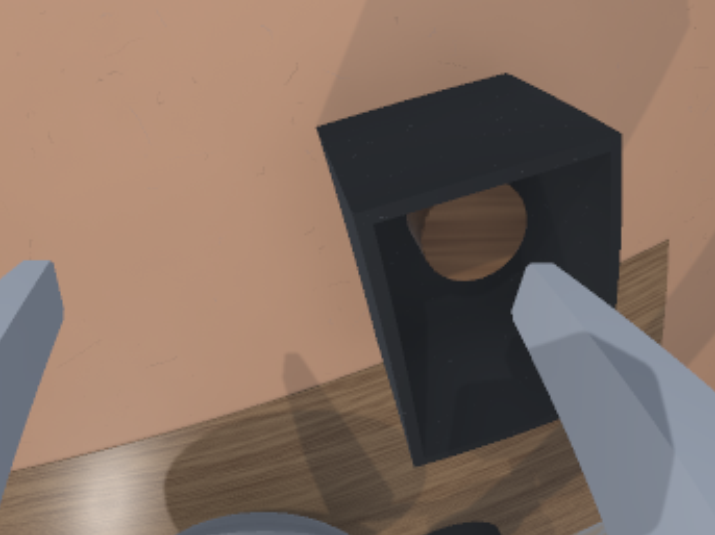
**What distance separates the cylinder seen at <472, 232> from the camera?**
210 mm

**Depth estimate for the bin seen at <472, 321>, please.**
255 mm

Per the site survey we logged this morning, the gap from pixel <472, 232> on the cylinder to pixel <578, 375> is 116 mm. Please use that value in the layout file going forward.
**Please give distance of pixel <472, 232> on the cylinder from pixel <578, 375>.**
116 mm

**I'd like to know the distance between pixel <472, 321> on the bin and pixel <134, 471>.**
211 mm

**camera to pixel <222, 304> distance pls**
231 mm

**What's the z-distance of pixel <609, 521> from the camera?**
77 mm

